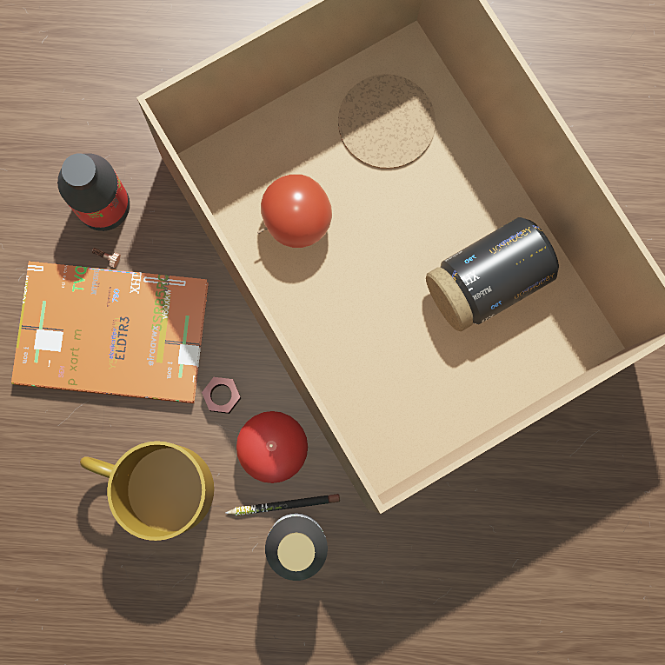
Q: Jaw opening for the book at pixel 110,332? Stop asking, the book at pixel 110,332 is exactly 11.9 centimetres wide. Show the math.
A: Actual size = 11.9 cm (your figure)
So the width is 11.9 cm.
